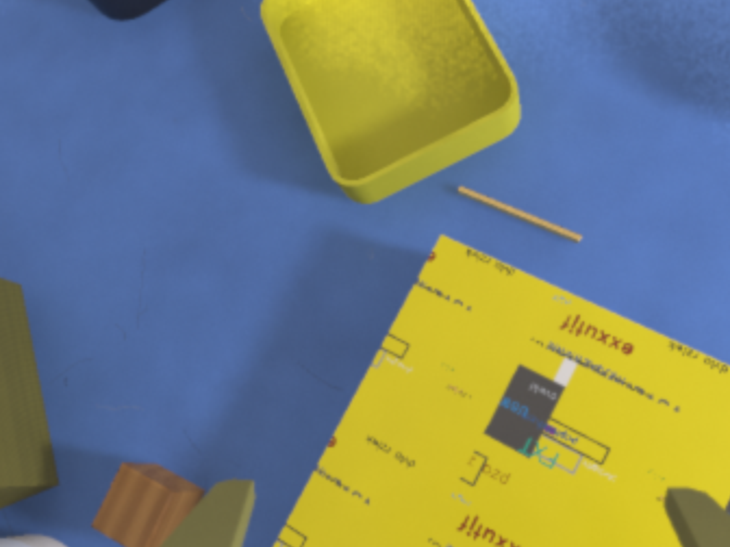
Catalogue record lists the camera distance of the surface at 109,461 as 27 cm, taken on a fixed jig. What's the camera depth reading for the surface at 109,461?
Measured from the camera, the surface at 109,461 is 27 cm away.

